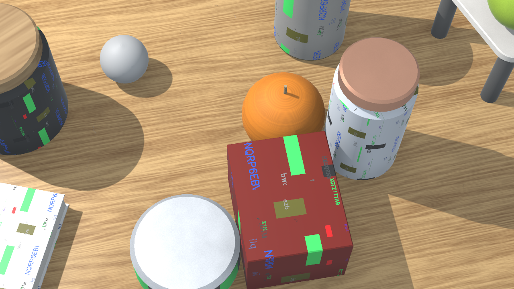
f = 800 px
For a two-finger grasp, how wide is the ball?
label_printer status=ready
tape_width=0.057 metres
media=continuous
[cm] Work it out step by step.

Distance from the camera ≈ 69.7 cm
Endpoints: (99, 59), (148, 59)
Span in pixels = 148 - 99 = 49 px
Real span = distance from the camera × span in pixels / focal length = 69.7 × 49 / 800 = 4.3 cm
